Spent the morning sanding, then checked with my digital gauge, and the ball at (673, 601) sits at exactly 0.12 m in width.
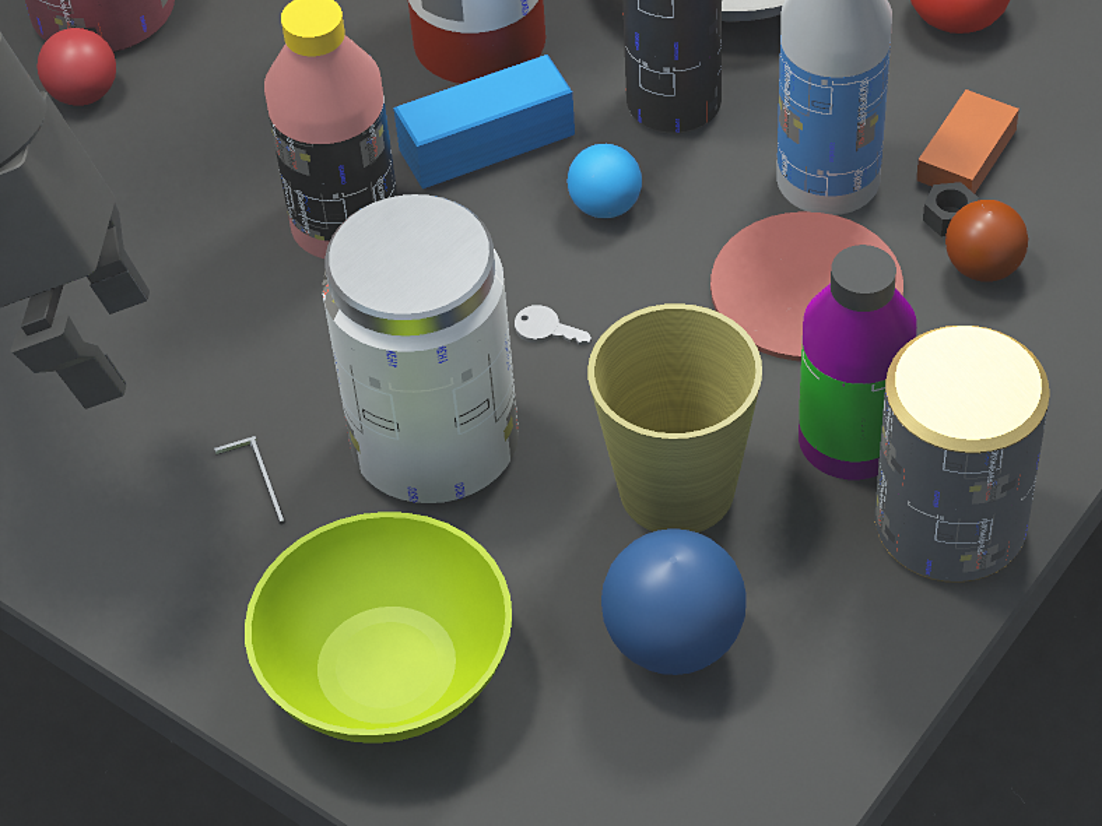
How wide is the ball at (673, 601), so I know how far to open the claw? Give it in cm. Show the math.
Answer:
Physical size: about 12.0 cm (your figure)
Answer: 12.0 cm
